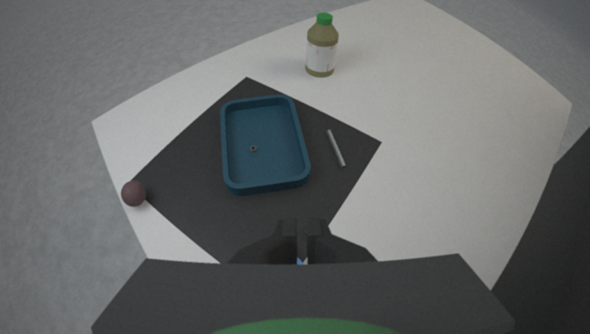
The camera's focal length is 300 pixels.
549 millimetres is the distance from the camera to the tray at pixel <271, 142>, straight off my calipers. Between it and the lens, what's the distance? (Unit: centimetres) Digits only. 54.9
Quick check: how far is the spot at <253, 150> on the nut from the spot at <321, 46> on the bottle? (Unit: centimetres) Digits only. 27
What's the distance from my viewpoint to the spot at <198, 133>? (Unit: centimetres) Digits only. 56.3
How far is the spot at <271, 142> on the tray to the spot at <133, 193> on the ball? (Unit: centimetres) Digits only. 26.4
